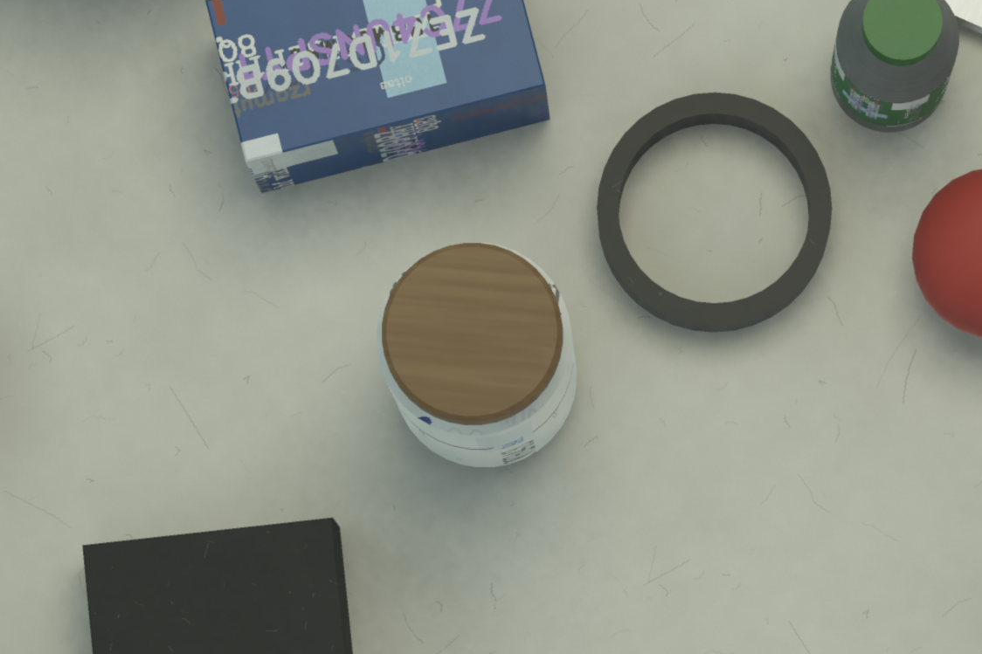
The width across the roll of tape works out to 0.09 m.
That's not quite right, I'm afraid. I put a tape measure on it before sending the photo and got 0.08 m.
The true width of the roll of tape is 0.08 m.
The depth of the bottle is 1.57 m.
